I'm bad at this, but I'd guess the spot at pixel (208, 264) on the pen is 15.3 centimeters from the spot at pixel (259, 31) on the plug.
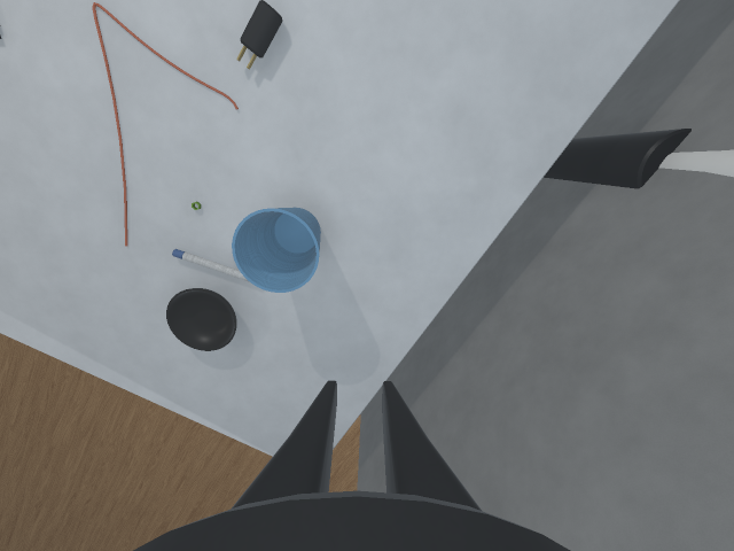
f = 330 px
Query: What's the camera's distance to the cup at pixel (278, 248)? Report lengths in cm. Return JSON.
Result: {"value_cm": 42.9}
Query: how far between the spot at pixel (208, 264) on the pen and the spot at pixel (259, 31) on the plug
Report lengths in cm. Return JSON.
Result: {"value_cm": 28}
